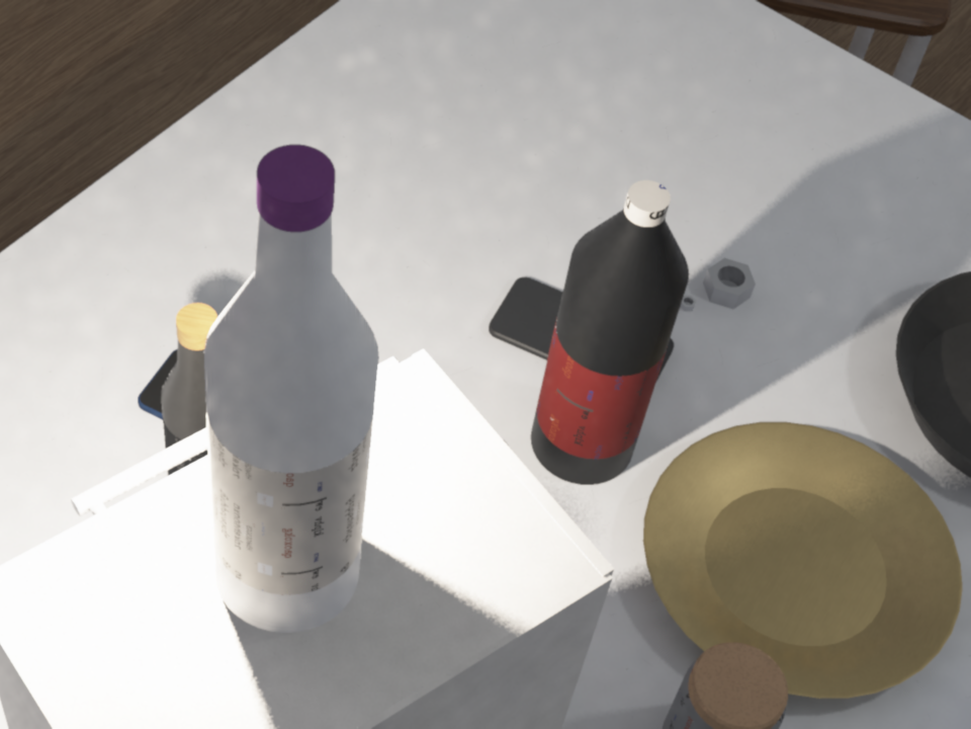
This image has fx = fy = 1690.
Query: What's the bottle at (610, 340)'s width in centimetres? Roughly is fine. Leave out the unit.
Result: 8
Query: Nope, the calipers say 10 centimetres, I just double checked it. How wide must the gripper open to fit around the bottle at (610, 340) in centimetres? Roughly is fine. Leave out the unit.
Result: 10
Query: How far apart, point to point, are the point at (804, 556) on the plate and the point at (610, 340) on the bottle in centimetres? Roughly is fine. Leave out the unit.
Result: 32
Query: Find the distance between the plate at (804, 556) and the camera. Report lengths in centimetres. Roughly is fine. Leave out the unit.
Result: 163
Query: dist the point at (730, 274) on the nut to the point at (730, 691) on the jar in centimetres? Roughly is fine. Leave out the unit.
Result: 56
